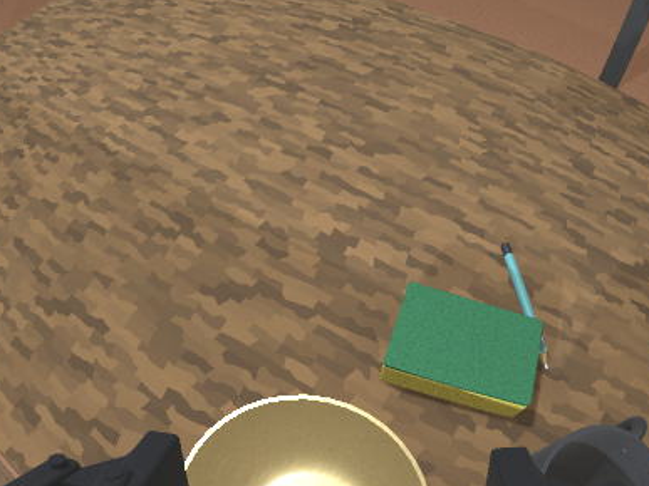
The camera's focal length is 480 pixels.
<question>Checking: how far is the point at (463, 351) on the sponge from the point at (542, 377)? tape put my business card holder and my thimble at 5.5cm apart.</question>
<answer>8.7cm.</answer>
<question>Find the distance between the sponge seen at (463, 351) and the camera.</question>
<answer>33.1cm.</answer>
